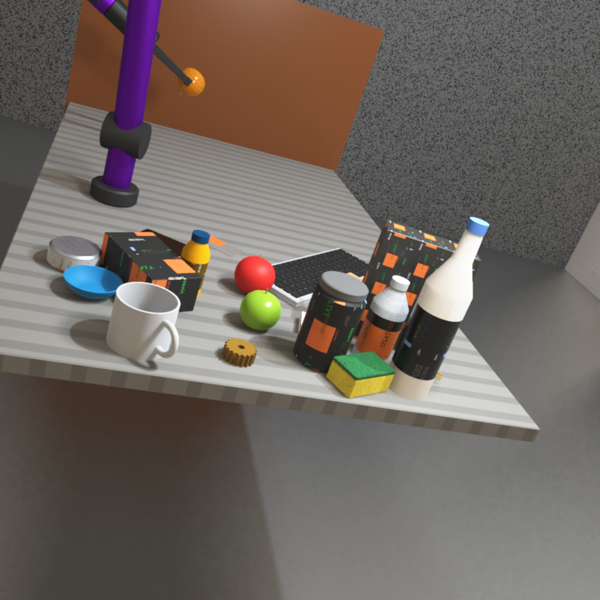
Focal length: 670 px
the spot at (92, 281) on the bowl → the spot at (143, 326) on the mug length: 22 cm
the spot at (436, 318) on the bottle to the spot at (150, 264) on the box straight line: 45.8 cm
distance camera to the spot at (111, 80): 205.3 cm
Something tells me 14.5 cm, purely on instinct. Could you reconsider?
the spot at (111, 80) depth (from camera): 205.3 cm
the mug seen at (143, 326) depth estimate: 91.6 cm
